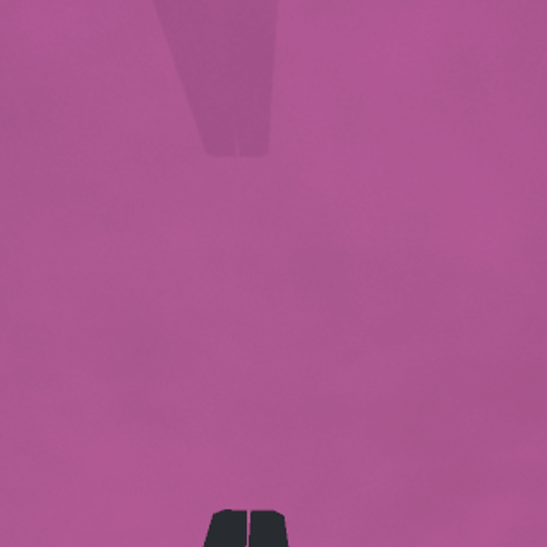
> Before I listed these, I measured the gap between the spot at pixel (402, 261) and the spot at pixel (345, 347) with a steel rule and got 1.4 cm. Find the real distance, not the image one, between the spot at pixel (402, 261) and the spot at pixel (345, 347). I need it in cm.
1.4 cm
